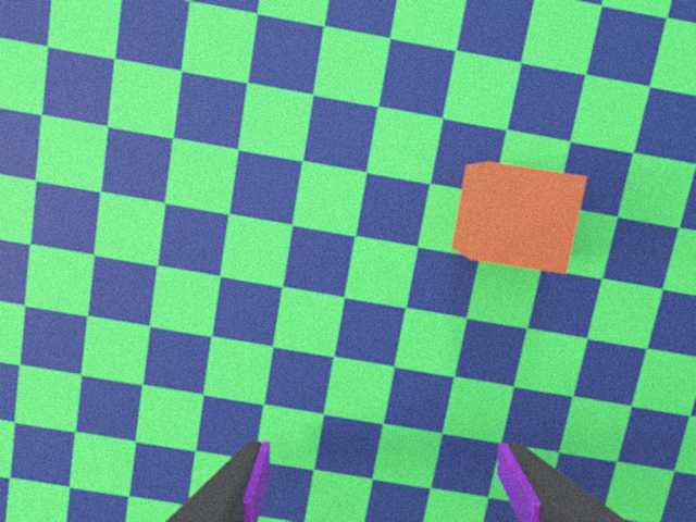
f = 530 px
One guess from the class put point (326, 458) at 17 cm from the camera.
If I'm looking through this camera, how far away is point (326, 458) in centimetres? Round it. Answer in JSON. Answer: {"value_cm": 16}
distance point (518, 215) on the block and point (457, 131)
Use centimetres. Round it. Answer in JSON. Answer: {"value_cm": 3}
